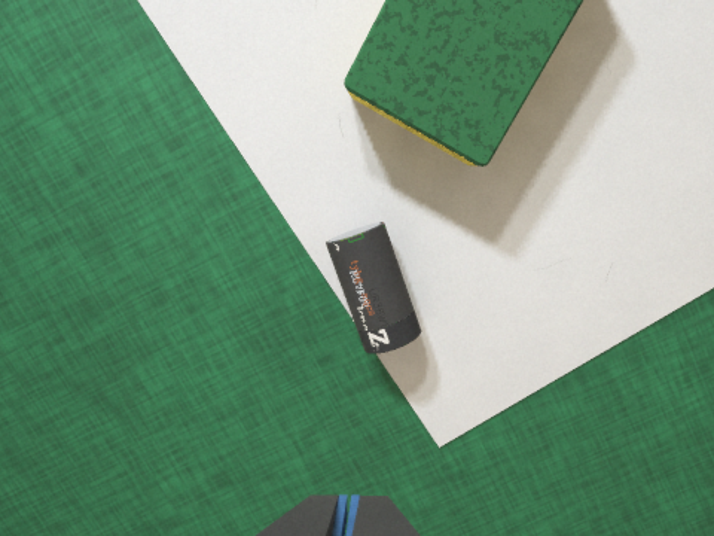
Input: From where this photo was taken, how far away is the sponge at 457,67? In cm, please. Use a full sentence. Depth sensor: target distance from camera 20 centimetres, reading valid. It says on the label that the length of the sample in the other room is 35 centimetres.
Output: The distance between the lens and the sponge at 457,67 is 20 centimetres.
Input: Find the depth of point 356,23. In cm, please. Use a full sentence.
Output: The distance between the lens and point 356,23 is 23 centimetres.
